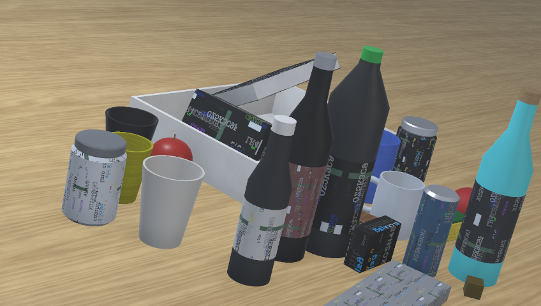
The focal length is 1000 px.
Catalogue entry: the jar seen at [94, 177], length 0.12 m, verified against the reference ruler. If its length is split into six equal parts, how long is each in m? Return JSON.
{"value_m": 0.02}
